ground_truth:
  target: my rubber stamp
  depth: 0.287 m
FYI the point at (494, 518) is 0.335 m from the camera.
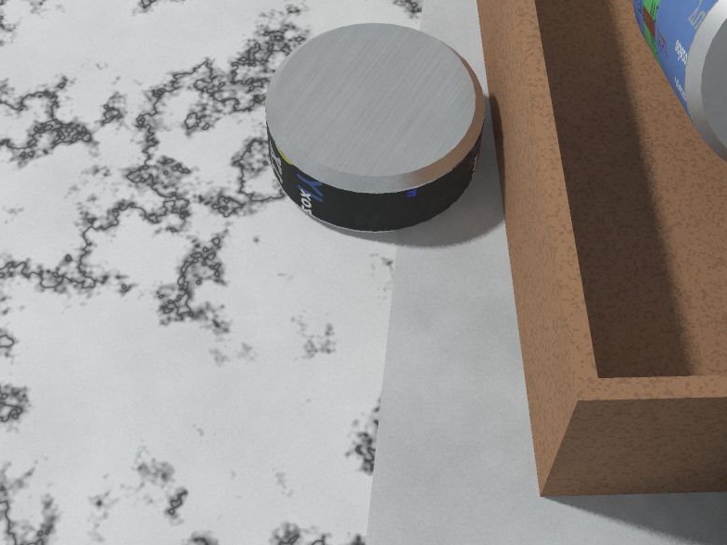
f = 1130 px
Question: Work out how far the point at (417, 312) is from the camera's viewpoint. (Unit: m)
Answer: 0.371 m

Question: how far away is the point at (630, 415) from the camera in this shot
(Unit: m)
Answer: 0.291 m

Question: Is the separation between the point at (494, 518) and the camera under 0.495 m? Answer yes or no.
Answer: Yes

